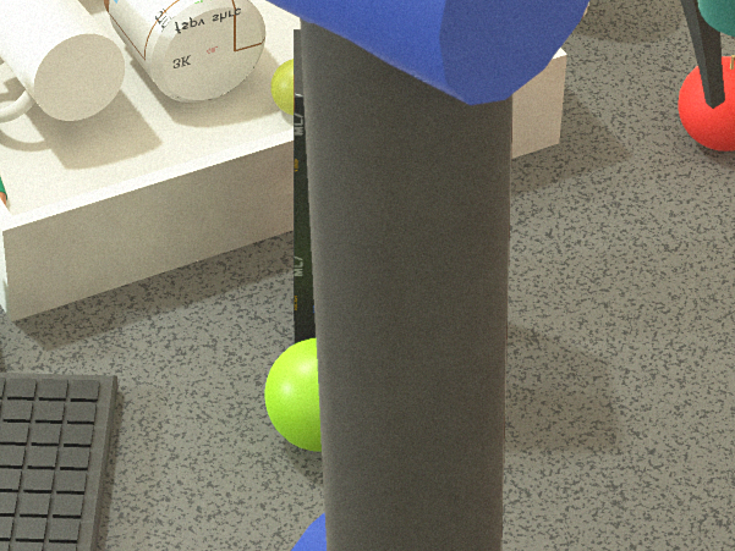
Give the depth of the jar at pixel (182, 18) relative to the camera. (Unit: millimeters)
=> 1708 mm.
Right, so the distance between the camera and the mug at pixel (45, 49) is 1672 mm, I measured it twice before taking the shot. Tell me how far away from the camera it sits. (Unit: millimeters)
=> 1672 mm.
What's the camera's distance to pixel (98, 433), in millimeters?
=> 1508 mm.
